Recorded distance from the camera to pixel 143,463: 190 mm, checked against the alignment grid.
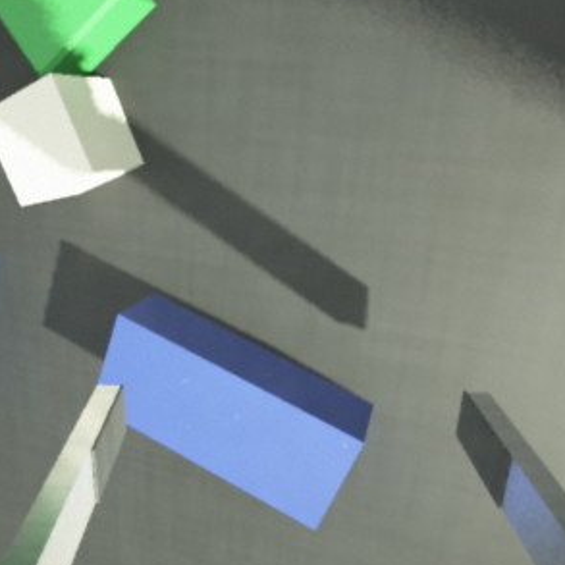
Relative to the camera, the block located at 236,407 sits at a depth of 148 mm.
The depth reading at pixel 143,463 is 190 mm.
